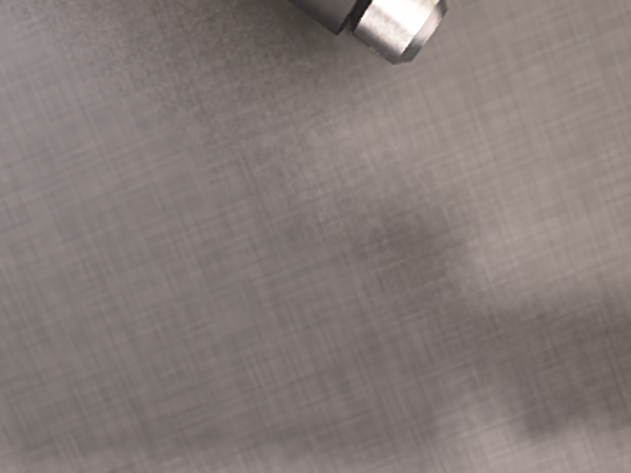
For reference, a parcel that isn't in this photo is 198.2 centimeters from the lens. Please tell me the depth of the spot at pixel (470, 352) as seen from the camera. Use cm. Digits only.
16.7
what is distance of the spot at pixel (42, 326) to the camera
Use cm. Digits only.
16.6
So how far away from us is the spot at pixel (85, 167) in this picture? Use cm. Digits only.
16.3
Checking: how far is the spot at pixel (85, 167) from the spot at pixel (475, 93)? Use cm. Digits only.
7.9
